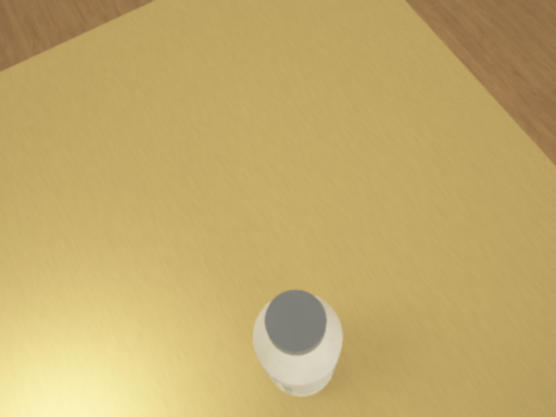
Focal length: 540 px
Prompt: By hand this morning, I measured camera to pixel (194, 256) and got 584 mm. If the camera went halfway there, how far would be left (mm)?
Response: 292 mm

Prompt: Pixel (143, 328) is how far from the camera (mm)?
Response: 556 mm

